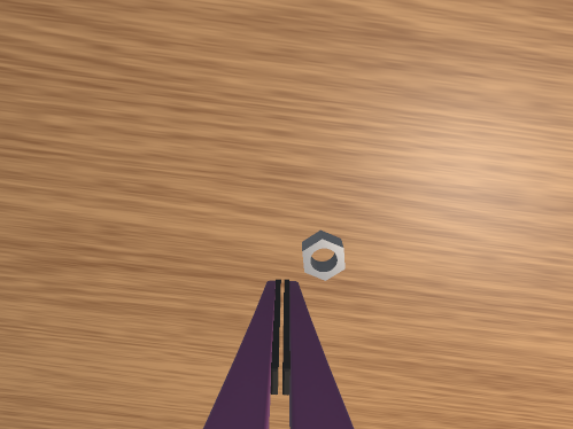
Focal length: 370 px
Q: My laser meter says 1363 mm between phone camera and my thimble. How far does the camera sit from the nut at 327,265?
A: approximately 243 mm
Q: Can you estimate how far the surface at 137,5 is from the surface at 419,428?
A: approximately 356 mm
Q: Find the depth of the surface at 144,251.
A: approximately 249 mm
